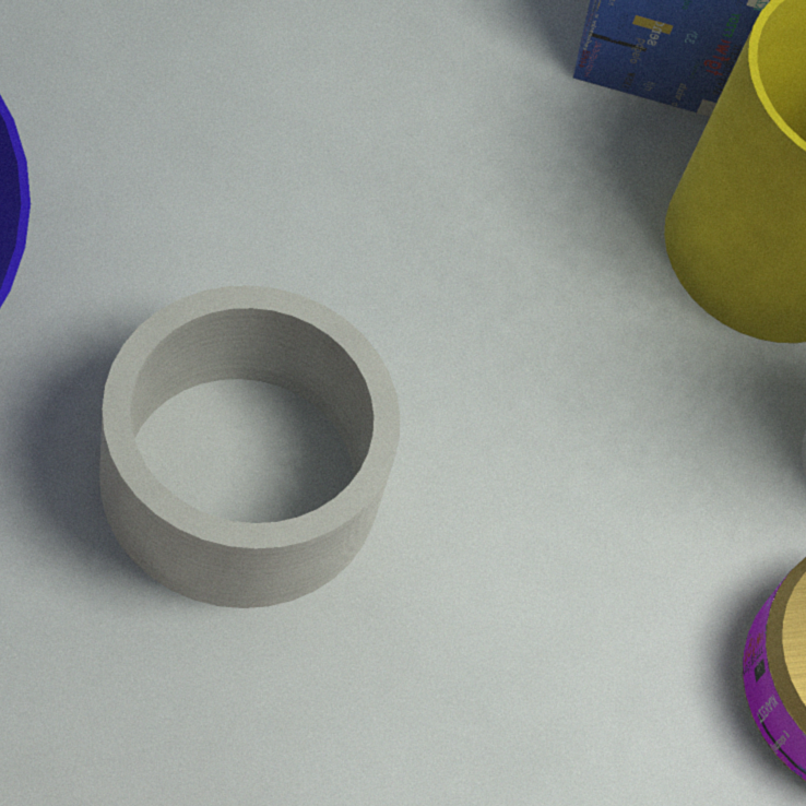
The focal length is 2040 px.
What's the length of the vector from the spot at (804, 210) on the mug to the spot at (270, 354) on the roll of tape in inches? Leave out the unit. 7.3
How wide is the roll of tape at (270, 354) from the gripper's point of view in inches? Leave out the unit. 3.6
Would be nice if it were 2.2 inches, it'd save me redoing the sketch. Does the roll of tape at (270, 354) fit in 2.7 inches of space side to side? No.
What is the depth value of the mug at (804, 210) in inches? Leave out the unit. 26.7
